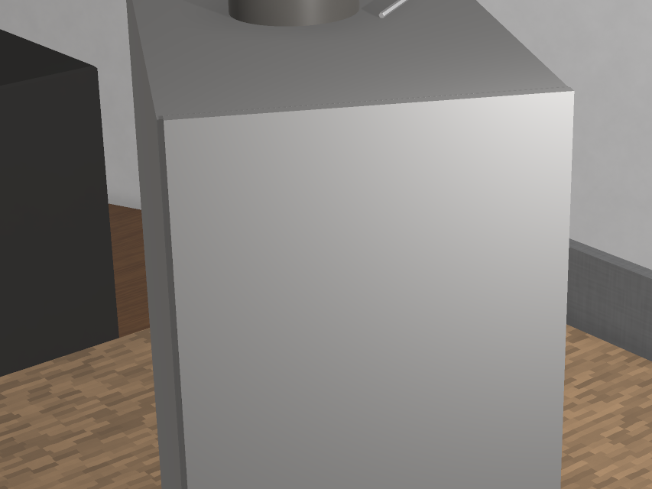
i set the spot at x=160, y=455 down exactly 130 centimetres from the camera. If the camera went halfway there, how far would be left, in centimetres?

65 centimetres

